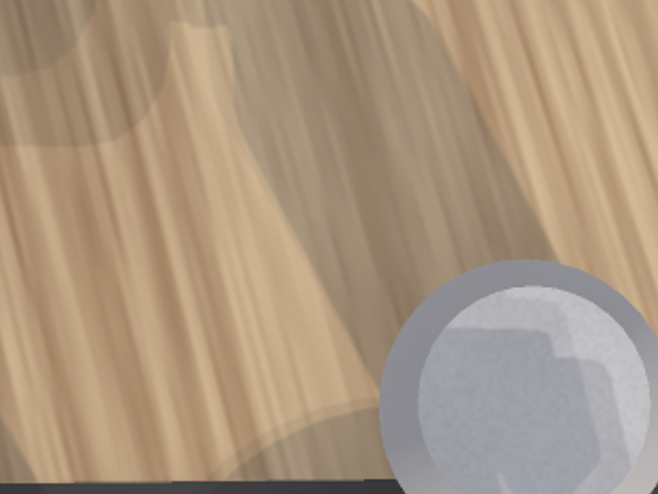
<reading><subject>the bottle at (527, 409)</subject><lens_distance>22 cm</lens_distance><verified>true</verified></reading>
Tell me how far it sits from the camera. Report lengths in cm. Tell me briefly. I'll go with the given 22 cm.
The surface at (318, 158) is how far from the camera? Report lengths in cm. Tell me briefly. 36.9 cm.
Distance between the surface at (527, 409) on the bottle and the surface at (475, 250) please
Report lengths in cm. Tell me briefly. I get 14.3 cm.
